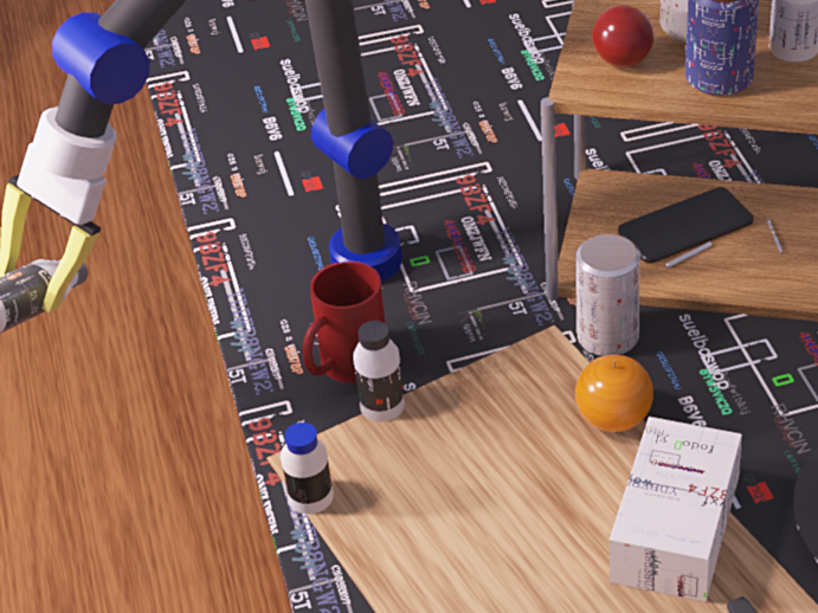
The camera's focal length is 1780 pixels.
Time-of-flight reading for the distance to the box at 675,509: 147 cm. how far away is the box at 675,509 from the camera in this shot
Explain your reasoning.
Distance from the camera: about 147.0 cm, as given
Answer: 147.0 cm
